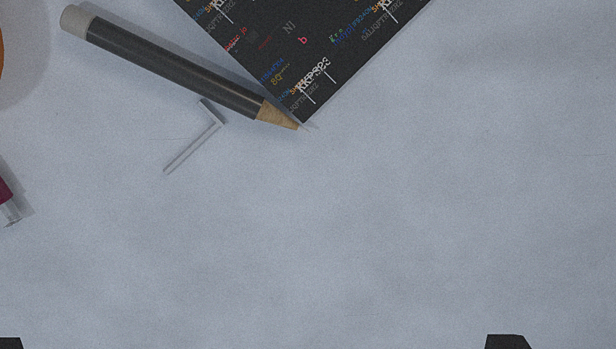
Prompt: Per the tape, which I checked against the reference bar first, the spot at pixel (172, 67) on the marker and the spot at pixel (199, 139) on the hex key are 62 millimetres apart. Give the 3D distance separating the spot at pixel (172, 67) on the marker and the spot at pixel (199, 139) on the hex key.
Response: 62 millimetres

